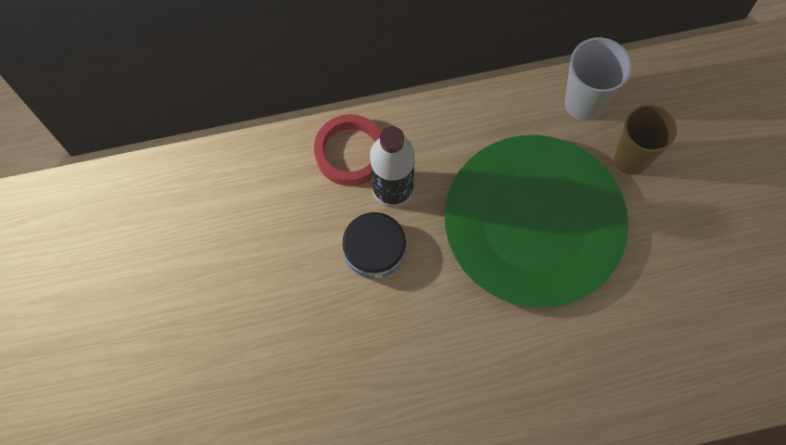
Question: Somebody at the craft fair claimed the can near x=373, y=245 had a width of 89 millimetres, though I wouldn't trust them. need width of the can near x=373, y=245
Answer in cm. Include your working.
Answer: Depth: about 119.1 cm
Edges: (342, 245), (405, 245)
Apparent size = 405 - 342 = 63 px
Focal length: about 900 px
Physical size = depth * apparent size / focal length = 119.1 * 63 / 900 = 8.3 cm
